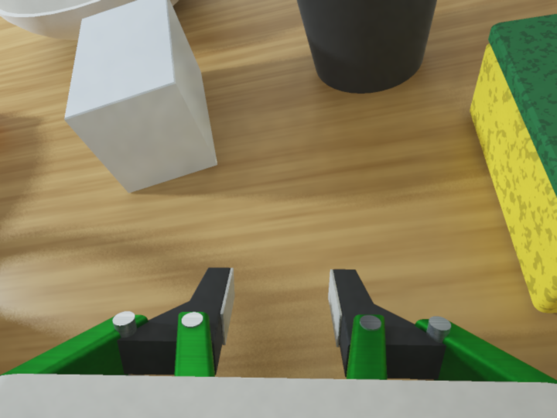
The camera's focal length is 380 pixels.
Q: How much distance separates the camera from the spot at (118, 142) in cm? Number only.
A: 15
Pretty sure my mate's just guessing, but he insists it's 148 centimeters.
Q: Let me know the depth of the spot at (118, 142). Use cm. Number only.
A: 15
